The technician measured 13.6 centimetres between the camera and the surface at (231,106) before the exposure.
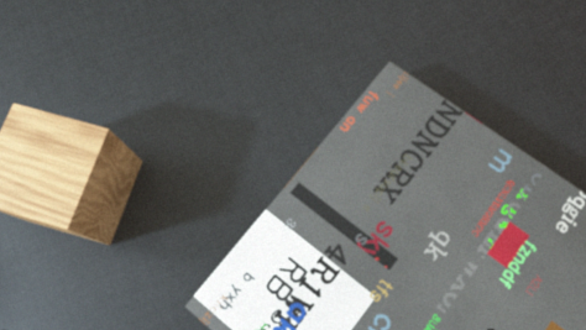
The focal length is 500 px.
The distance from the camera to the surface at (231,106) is 13.6 centimetres.
